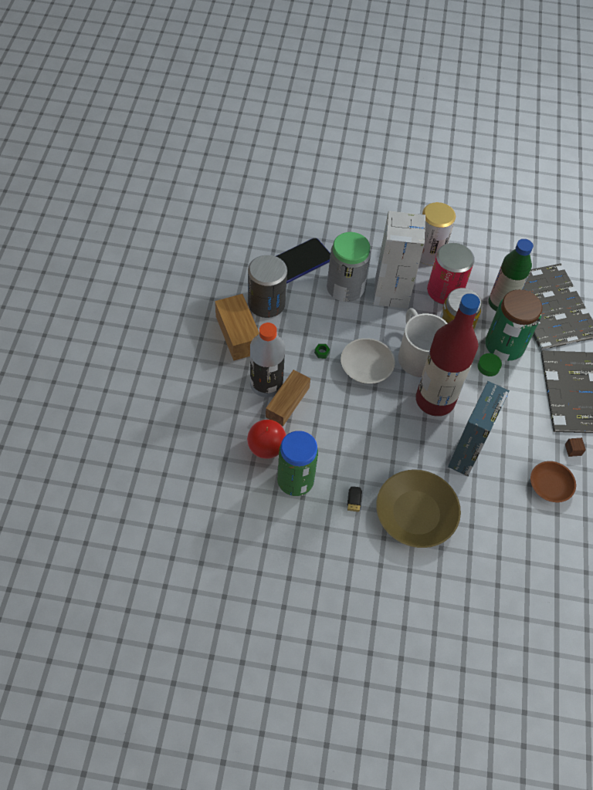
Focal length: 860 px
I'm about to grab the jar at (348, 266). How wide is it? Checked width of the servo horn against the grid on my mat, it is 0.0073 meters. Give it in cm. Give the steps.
Distance ≈ 164.9 cm
Endpoints: (329, 264), (368, 269)
Apparent span = √((368 − 329)² + (269 − 264)²) = 39 px
Real span = distance × apparent span ÷ focal length = 164.9 × 39 ÷ 860 = 7.5 cm
